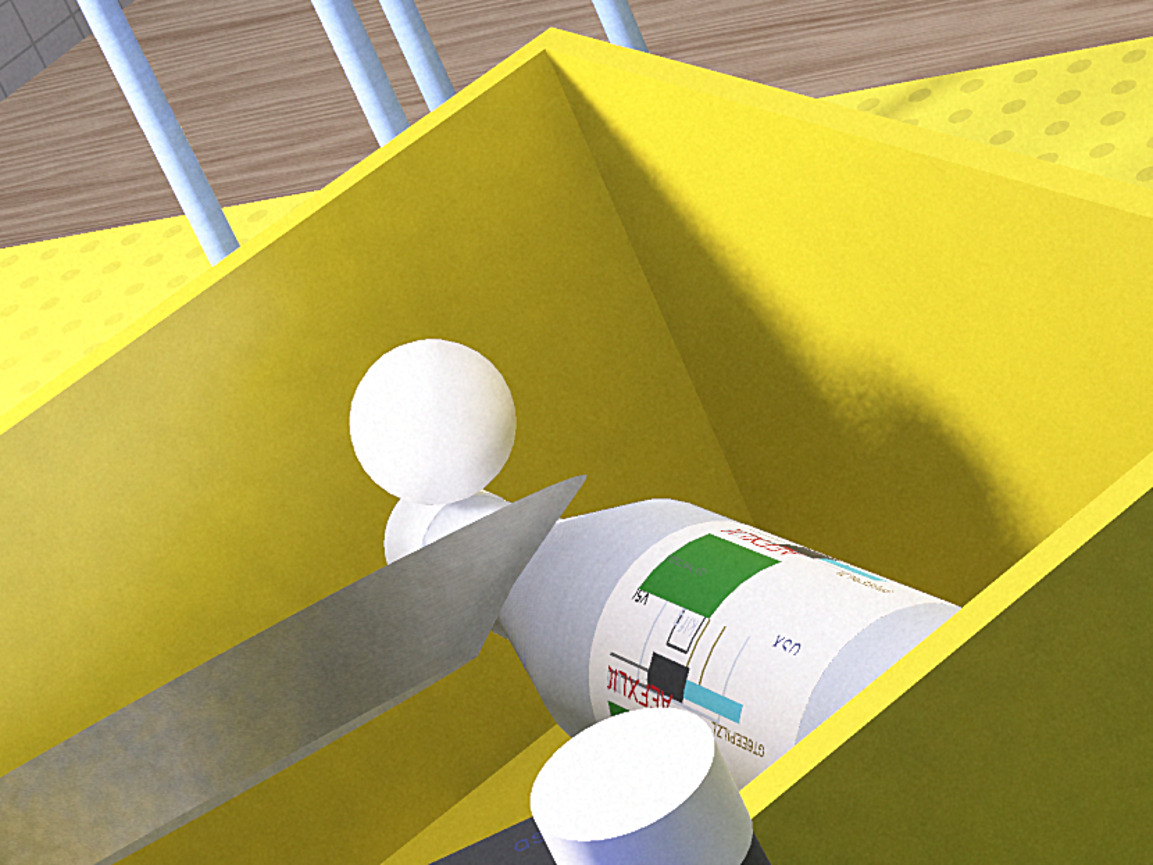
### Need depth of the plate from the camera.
71.8 cm

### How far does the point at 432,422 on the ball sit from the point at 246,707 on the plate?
15.9 cm

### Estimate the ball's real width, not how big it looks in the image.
3.9 cm

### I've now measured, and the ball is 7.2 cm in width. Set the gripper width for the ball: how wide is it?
7.2 cm

